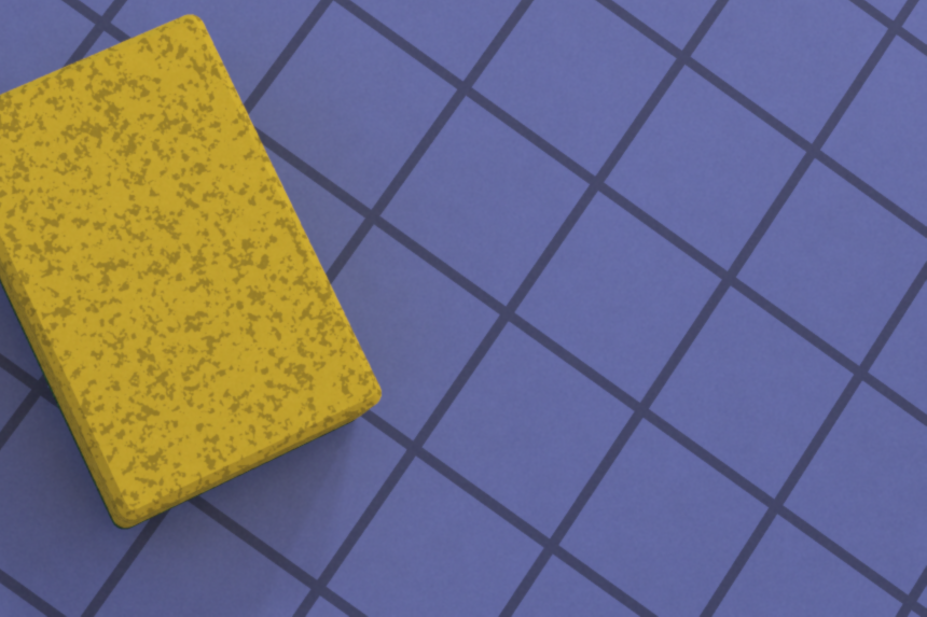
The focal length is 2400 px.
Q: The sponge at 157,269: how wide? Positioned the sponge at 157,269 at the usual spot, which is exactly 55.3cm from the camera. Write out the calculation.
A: Distance = 55.3 cm (as stated)
Opposite edges: (23, 330), (291, 204)
Apparent span = sqrt((291 - 23)^2 + (330 - 204)^2) = 296 px
Real span = distance * apparent span / focal length = 55.3 * 296 / 2400 = 6.8 cm
